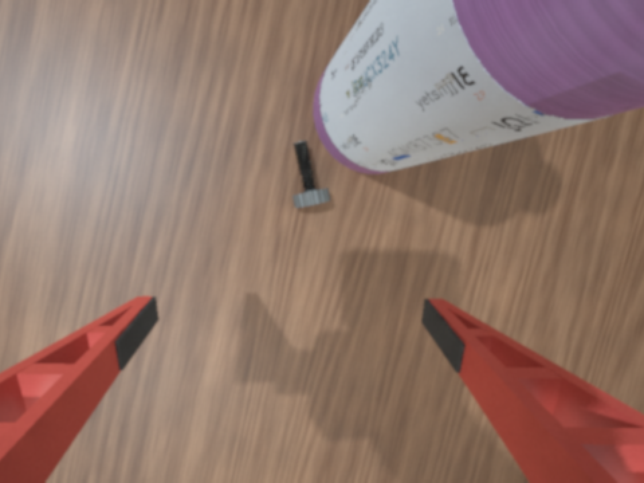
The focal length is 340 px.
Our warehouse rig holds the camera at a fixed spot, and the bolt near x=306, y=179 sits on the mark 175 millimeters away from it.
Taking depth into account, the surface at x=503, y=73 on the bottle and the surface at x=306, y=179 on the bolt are 110 millimeters apart.
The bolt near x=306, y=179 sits 175 millimeters from the camera.
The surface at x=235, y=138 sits 175 millimeters from the camera.
